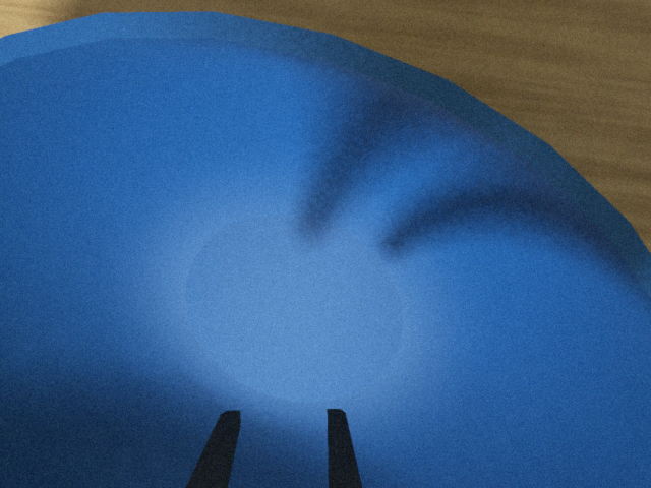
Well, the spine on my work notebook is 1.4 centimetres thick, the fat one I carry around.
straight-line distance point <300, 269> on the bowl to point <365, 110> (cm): 6.4
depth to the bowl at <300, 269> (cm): 14.1
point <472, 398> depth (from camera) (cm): 13.7
